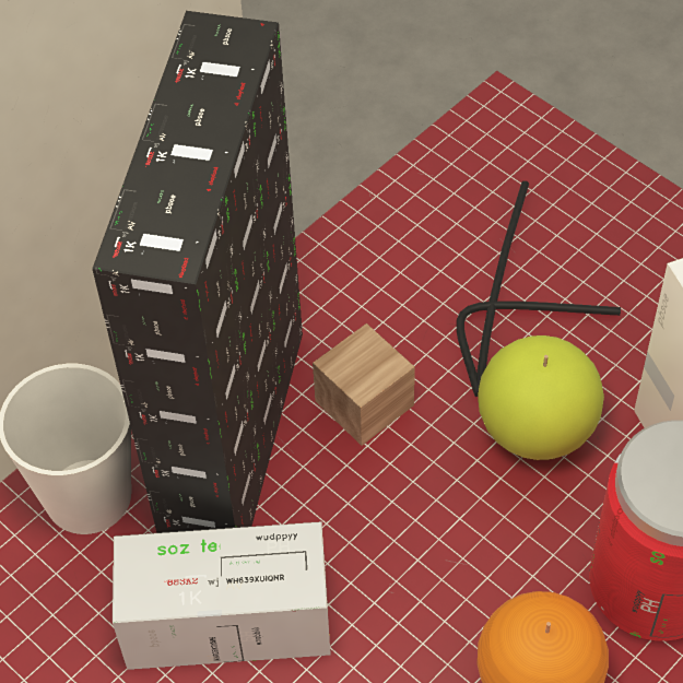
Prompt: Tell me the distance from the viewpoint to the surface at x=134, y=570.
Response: 99 cm.

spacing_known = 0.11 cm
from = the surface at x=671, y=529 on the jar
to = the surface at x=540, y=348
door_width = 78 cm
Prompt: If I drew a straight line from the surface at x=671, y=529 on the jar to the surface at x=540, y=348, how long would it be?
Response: I think there's been a mix-up: it looks like 18.9 cm, not 0.11 cm.

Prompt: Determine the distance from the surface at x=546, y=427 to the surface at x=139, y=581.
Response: 27.6 cm.

